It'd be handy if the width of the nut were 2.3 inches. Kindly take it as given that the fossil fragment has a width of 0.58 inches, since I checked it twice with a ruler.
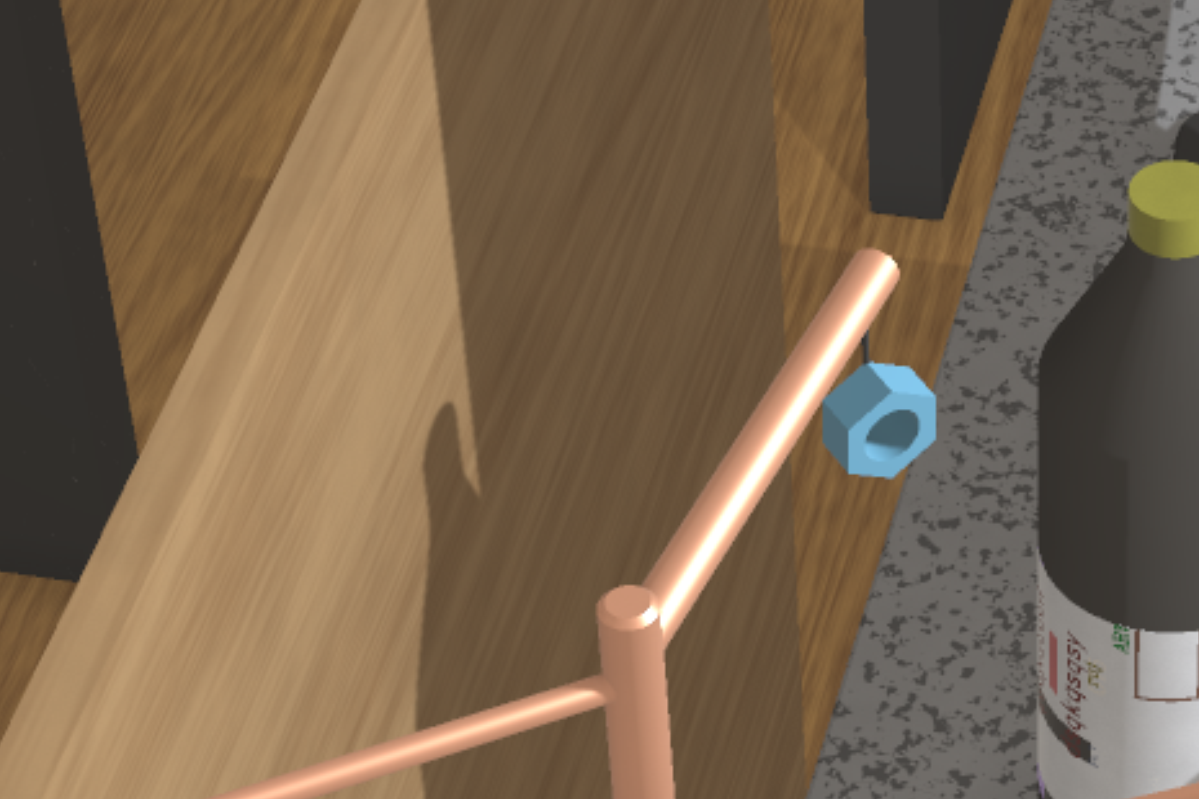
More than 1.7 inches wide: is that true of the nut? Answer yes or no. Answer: no
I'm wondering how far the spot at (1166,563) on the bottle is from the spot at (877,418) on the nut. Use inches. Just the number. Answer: 15
